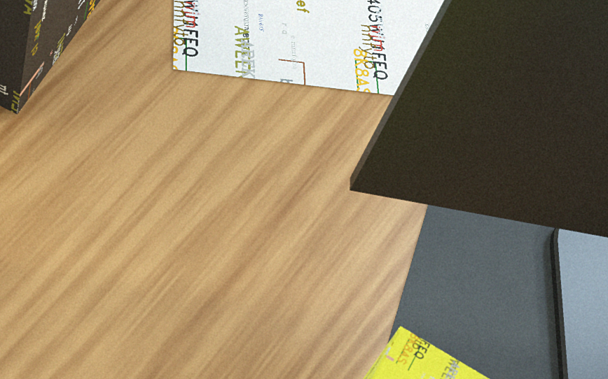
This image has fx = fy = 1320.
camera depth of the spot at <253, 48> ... 86.8 cm
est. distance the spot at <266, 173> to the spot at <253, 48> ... 9.7 cm
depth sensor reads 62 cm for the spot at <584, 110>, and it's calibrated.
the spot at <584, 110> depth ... 62 cm
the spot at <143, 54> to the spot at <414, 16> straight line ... 19.8 cm
